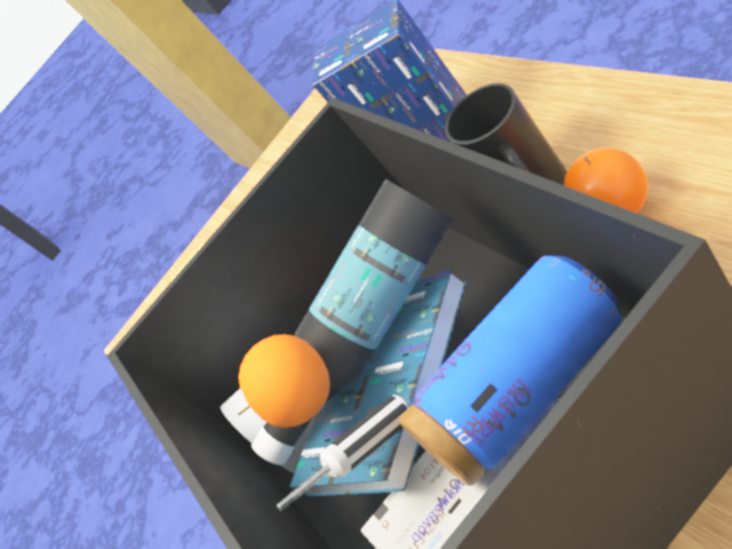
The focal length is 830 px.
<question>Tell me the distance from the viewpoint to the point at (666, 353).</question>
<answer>44.3 cm.</answer>
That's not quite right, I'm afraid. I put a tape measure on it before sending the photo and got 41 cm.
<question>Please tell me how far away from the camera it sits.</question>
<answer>41 cm.</answer>
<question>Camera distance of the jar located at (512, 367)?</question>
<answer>47.1 cm.</answer>
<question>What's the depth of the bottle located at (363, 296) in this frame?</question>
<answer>56.2 cm.</answer>
